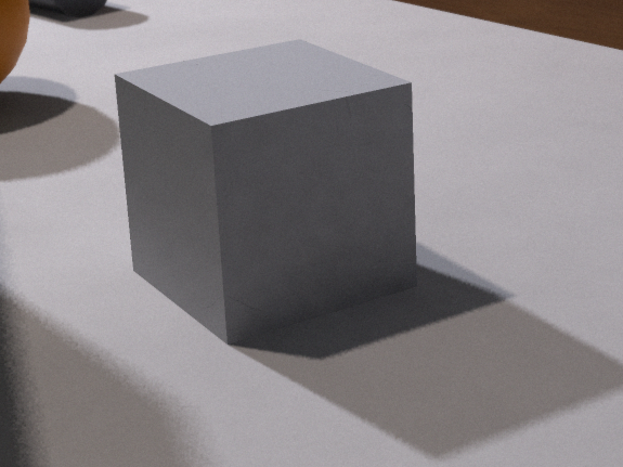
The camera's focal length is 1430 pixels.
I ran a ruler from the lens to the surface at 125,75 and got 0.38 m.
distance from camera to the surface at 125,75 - 0.38 m
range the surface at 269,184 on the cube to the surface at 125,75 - 0.058 m
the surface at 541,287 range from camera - 0.378 m
